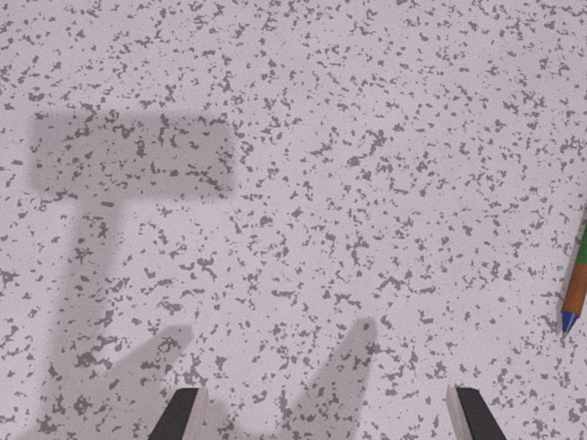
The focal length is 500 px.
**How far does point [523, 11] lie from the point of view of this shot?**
approx. 24 cm

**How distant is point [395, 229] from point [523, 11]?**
approx. 14 cm

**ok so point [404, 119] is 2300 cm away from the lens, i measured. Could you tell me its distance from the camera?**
I think there's been a mix-up: it looks like 22 cm, not 2300 cm.

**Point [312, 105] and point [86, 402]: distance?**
approx. 14 cm

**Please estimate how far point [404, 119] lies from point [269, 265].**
approx. 9 cm

